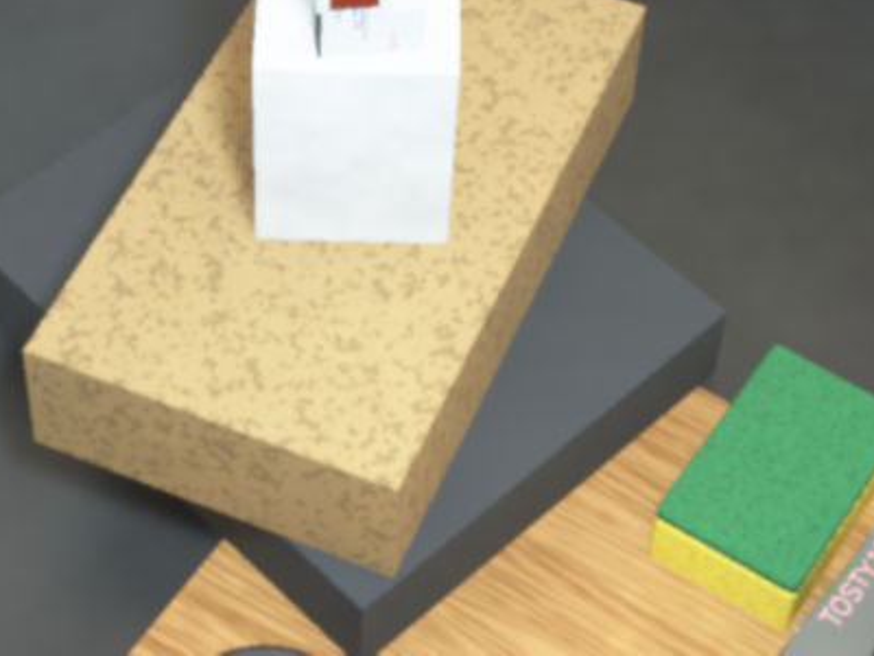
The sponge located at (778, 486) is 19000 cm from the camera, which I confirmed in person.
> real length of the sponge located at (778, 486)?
10.2 cm.
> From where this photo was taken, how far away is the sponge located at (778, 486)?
19000 cm can't be right. It looks like about 106.7 cm.
